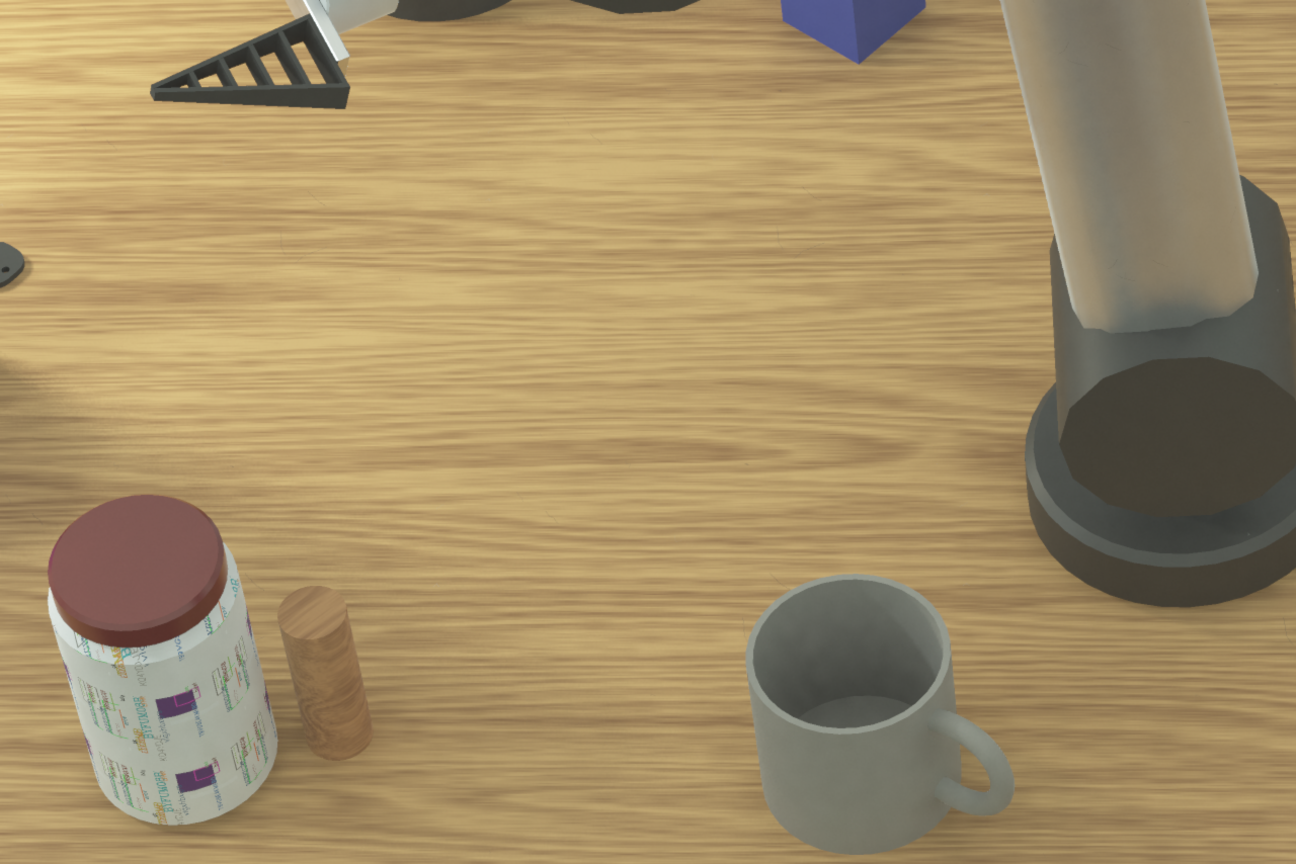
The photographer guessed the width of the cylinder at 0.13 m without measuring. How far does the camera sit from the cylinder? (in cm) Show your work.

True size ≈ 2.8 cm
Endpoints: (293, 680), (358, 665)
Size in pixels = √((358 - 293)² + (680 - 665)²) = 67 px
Focal length ≈ 5430 px
Depth = focal length · true size / size in pixels = 5430 · 2.8 / 67 = 226.9 cm
